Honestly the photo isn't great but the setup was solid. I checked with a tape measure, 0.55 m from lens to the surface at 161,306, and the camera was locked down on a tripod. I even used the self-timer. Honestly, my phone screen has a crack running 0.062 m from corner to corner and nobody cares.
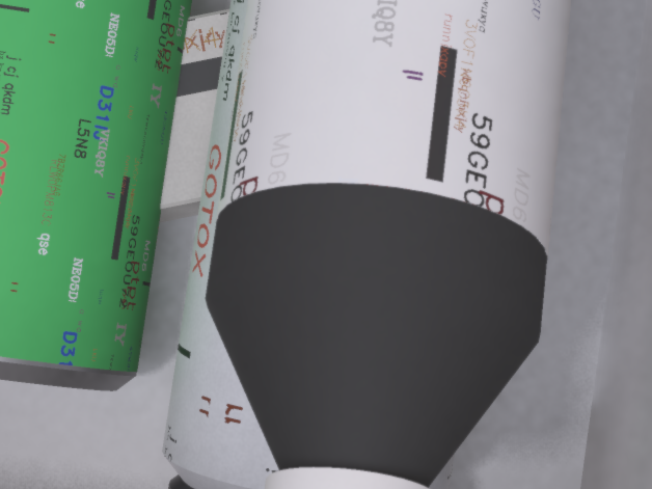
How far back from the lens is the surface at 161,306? 0.55 m.
